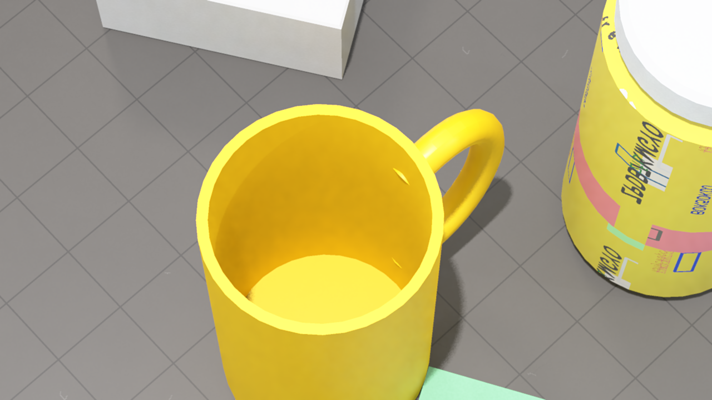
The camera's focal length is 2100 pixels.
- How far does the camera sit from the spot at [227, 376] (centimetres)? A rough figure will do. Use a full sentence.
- In camera coordinates, the spot at [227, 376] has a depth of 65 cm.
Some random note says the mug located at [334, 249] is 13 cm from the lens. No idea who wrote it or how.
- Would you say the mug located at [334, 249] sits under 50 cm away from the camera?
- No
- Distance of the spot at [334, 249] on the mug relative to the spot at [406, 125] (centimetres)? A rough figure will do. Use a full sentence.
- The direct distance between the spot at [334, 249] on the mug and the spot at [406, 125] works out to 5 cm.
